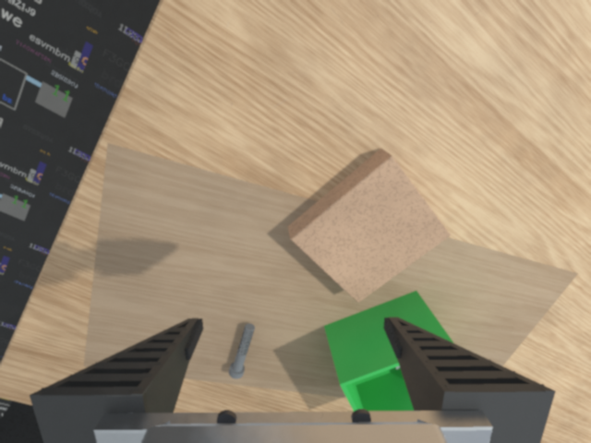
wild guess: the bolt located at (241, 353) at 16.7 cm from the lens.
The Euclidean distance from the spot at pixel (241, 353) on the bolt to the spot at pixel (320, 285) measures 10.3 cm.
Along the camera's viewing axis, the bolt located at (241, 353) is 32.3 cm out.
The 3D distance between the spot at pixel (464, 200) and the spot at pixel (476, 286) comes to 10.3 cm.
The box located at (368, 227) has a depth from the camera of 26.3 cm.
